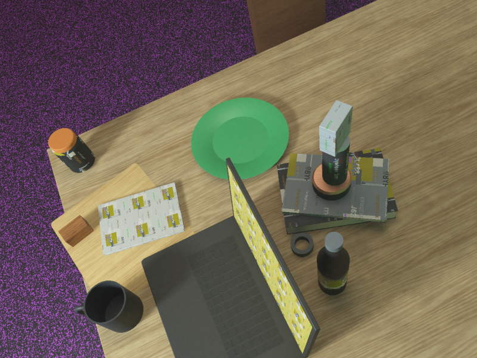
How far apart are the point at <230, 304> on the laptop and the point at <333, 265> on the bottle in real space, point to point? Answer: 10.4 inches
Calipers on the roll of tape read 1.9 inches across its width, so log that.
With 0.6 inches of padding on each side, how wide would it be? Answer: 3.1 inches
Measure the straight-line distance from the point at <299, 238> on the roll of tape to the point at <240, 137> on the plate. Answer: 12.3 inches
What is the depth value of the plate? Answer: 42 inches
